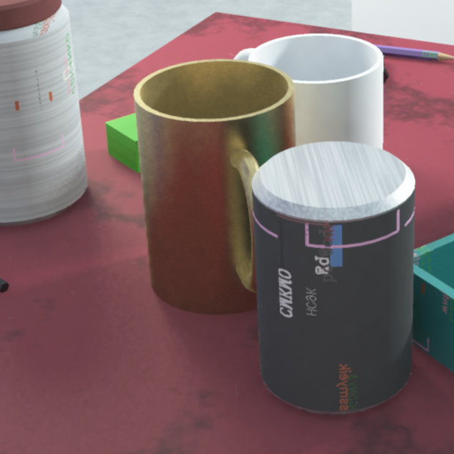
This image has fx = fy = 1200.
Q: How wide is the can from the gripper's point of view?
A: 0.072 metres
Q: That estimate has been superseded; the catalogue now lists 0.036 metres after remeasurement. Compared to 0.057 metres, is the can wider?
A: no
